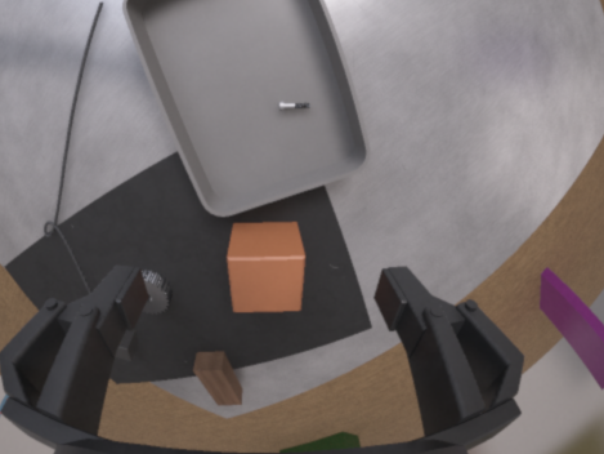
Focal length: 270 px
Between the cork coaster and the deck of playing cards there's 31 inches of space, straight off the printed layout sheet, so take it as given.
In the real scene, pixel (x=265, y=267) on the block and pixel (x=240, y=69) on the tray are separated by 5.2 inches, point to point.
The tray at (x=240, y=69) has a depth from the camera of 6.2 inches.
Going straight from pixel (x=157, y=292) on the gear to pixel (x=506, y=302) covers 83.8 inches.
